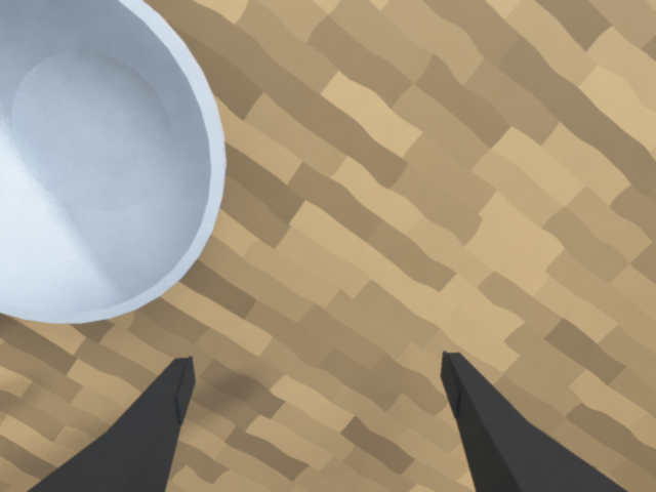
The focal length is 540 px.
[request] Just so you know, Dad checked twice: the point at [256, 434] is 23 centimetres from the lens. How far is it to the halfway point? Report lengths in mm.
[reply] 115 millimeters
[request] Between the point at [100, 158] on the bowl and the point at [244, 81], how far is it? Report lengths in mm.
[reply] 56 millimeters
